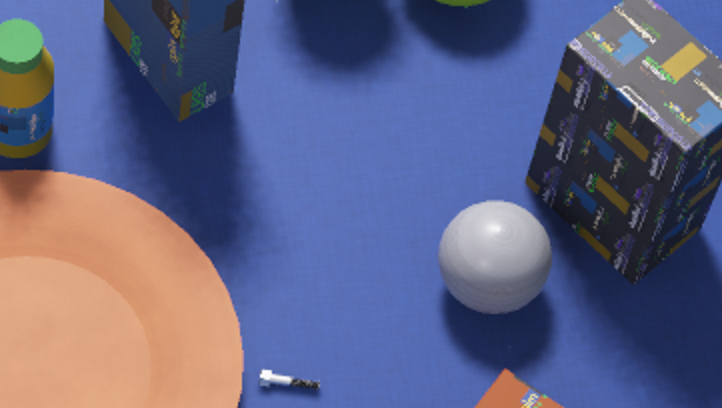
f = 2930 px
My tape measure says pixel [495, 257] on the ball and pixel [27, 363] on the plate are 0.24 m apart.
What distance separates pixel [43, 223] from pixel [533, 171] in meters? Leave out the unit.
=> 0.26
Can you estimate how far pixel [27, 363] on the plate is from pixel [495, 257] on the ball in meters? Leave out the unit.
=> 0.24
